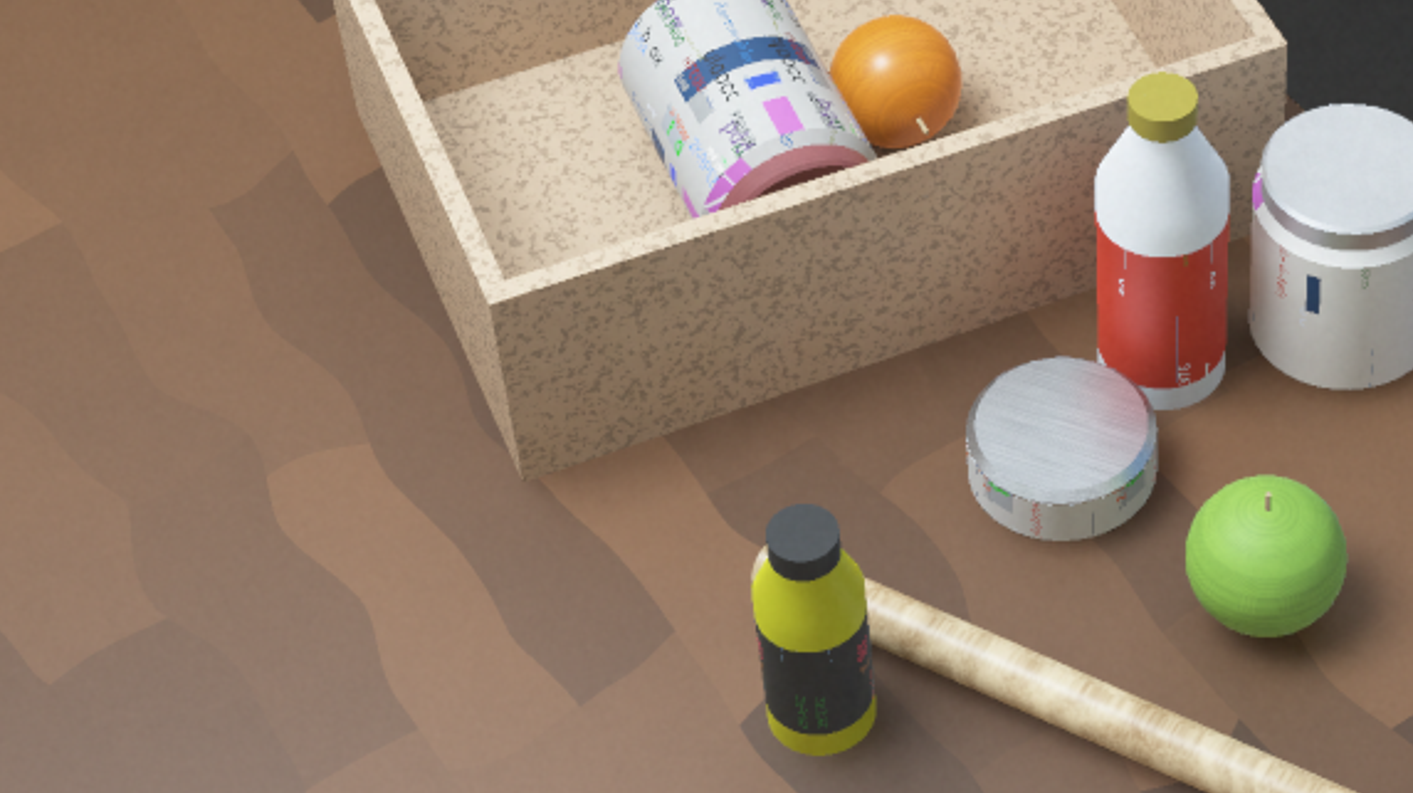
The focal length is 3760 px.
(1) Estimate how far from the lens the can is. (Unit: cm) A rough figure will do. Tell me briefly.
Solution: It's 166 centimetres away.
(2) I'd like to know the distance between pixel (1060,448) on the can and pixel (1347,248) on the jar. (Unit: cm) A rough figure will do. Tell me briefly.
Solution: My estimate is 15 centimetres.
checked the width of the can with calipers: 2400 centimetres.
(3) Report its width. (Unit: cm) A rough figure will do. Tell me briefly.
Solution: About 8 centimetres, going by the photo. Is 2400 centimetres a typo?
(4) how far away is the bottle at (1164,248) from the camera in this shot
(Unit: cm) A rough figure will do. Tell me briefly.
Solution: Somewhere near 164 centimetres.
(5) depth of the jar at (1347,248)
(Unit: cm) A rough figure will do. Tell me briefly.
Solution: It's 165 centimetres away.
